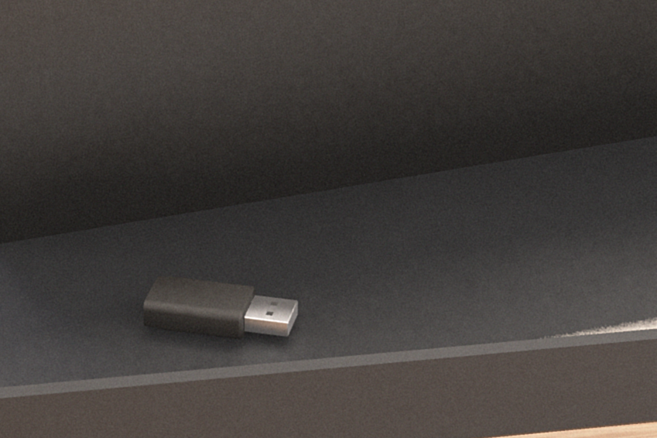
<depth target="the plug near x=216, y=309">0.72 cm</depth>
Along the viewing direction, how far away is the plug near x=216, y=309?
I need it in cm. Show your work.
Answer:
0.72 cm can't be right, so I'll go by the picture.
Real size: about 4.0 cm
Edge pixels: (145, 300), (294, 318)
Apparent size = sqrt((294 - 145)^2 + (318 - 300)^2) = 150 px
Focal length: about 2730 px
Distance = focal length * real size / apparent size = 2730 * 4.0 / 150 = 72.8 cm
